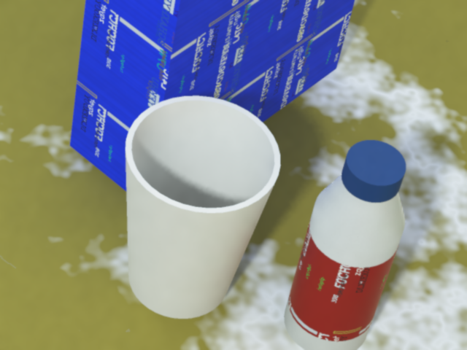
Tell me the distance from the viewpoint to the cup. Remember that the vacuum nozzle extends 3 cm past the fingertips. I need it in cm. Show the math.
Physical size: about 12.2 cm
Edge pixels: (202, 96), (202, 314)
Size in pixels = 314 - 96 = 218 px
Focal length: about 1690 px
Depth = focal length * physical size / size in pixels = 1690 * 12.2 / 218 = 94.6 cm
